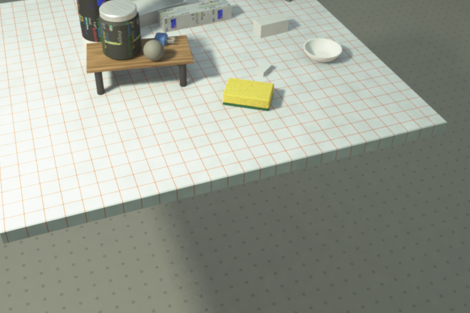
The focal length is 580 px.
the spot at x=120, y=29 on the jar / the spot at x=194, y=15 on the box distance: 0.32 m
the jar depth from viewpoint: 1.15 m
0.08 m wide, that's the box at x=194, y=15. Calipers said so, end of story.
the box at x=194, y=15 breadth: 0.08 m
